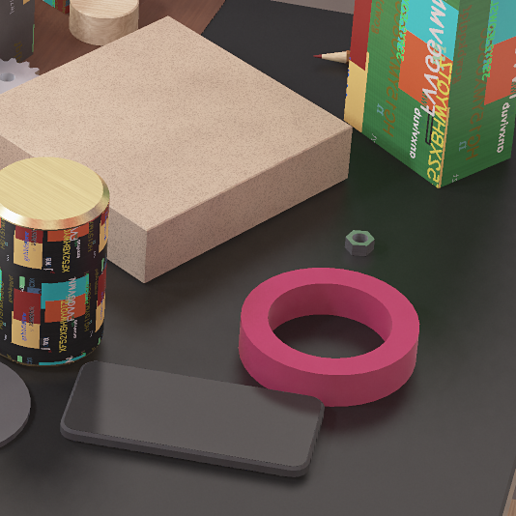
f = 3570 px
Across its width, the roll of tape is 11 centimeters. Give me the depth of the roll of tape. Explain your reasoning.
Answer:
Actual size ≈ 11.0 cm (given)
Opposite edges: (239, 329), (416, 345)
Size in the image = √((416 − 239)² + (345 − 329)²) = 178 px
Depth = focal length × actual size ÷ size in the image = 3570 × 11.0 ÷ 178 = 220.6 cm
